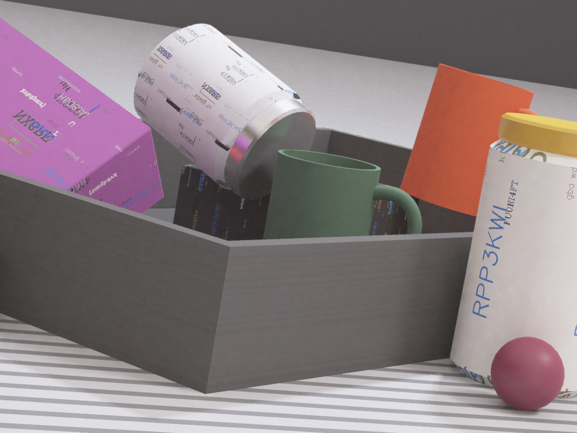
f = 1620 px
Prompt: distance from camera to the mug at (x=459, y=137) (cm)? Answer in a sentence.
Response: The z-distance from the camera to the mug at (x=459, y=137) is 125.1 cm.

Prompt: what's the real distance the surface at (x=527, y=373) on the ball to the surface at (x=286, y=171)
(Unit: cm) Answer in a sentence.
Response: In the real scene, the surface at (x=527, y=373) on the ball and the surface at (x=286, y=171) are separated by 29.9 cm, point to point.

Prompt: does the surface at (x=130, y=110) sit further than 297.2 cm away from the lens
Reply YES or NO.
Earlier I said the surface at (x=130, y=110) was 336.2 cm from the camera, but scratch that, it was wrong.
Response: NO

